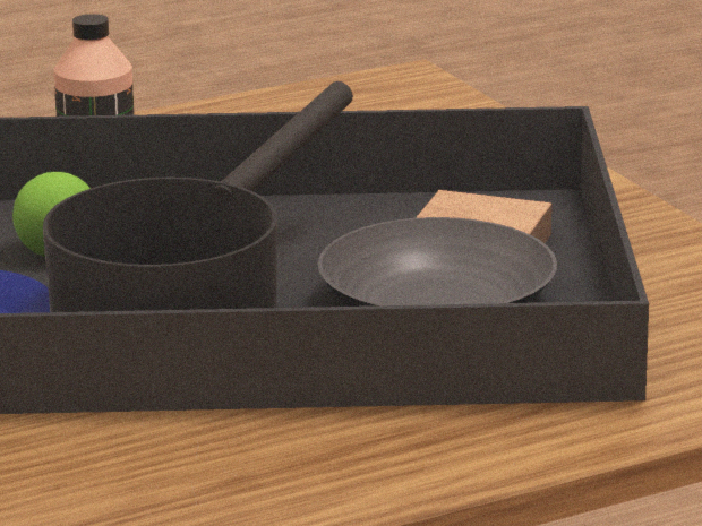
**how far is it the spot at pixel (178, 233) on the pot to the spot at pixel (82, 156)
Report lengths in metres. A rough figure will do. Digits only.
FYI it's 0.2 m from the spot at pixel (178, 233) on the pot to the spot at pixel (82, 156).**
0.2

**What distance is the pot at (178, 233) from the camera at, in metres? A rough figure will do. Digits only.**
1.9

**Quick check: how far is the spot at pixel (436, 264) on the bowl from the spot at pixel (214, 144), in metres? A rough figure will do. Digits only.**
0.2

